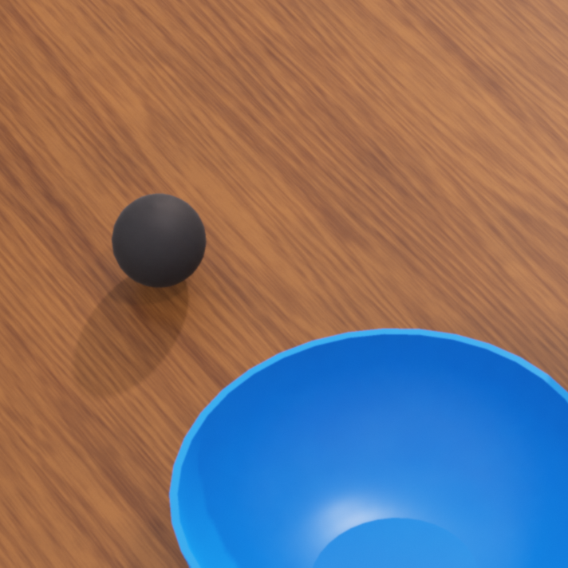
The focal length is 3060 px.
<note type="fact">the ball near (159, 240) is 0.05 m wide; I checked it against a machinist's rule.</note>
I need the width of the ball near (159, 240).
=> 0.05 m
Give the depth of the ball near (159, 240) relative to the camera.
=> 1.63 m
